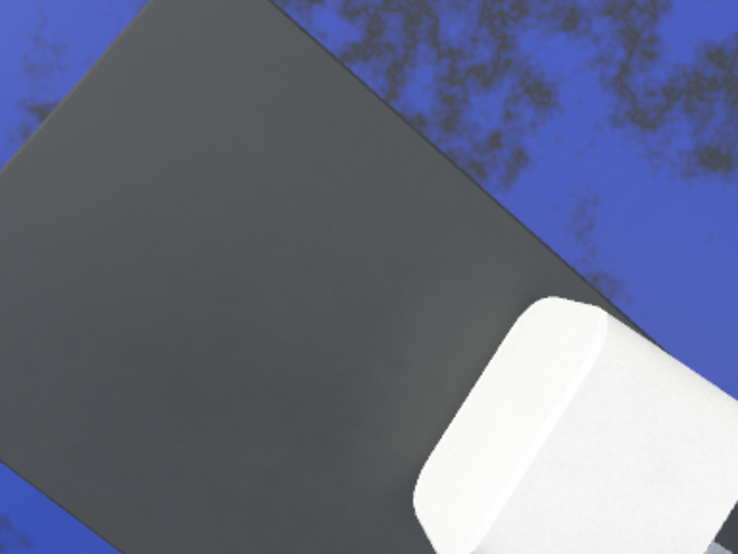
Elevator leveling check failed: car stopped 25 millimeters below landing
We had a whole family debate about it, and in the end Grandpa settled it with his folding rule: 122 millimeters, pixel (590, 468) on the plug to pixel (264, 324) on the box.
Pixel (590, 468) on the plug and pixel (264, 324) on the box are 122 millimeters apart.
